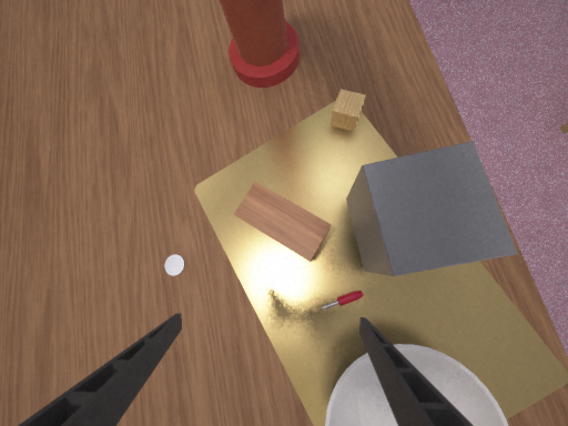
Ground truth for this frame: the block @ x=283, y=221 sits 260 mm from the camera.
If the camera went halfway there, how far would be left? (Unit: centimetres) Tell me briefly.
That would be 13cm.

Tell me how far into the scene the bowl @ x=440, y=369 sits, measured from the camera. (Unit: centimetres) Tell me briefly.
It's 23.5cm away.

